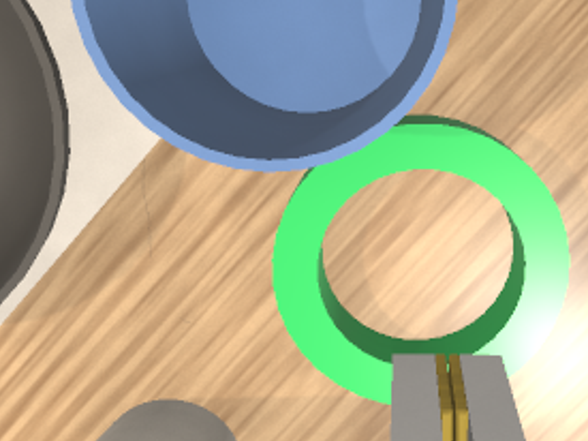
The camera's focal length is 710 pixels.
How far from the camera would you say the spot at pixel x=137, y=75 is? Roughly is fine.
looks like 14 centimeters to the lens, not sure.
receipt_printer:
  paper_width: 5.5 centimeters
19 centimeters
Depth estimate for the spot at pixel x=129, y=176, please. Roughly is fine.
28 centimeters
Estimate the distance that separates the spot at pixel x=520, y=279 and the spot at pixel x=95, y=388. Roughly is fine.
18 centimeters
